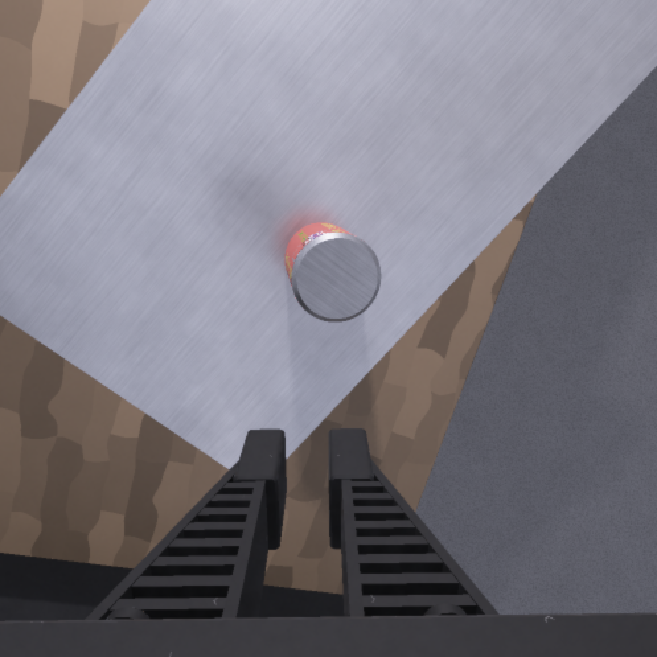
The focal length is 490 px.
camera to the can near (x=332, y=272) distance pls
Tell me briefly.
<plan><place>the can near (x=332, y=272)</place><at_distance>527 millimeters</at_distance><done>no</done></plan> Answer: That's 391 millimeters.
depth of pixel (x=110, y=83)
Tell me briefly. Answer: Roughly 429 millimeters from the viewpoint.
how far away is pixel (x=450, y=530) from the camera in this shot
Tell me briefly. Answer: Estimated at 1638 millimeters.
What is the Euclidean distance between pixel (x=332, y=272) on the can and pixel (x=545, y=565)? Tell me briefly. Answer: Estimated: 1795 millimeters.
